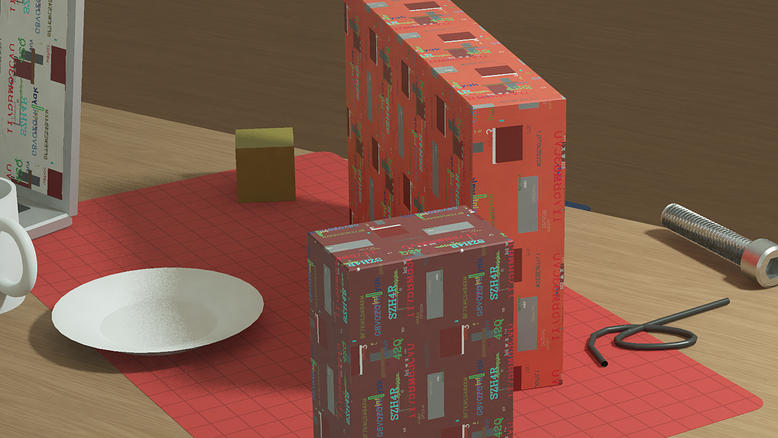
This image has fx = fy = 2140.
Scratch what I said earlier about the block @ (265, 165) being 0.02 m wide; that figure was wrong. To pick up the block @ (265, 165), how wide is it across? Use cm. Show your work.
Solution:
Distance ≈ 166.9 cm
Opposite edges: (236, 166), (294, 164)
Size in the image = √((294 - 236)² + (166 - 164)²) = 58 px
Physical size = distance · size in the image / focal length = 166.9 · 58 / 2140 = 4.5 cm
